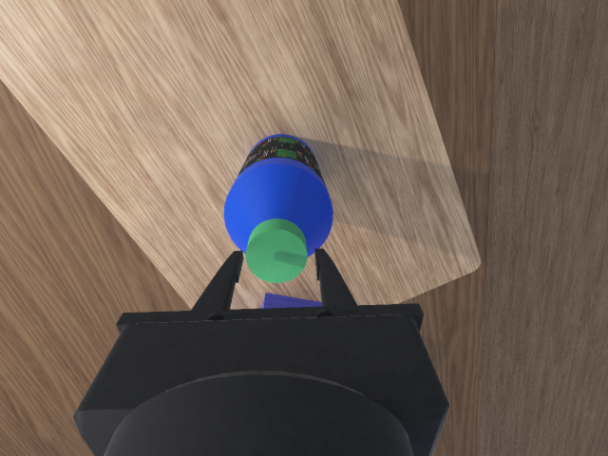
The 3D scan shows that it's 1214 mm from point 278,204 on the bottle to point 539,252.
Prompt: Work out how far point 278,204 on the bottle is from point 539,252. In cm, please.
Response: 121.4

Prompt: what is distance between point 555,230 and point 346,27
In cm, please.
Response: 113.7

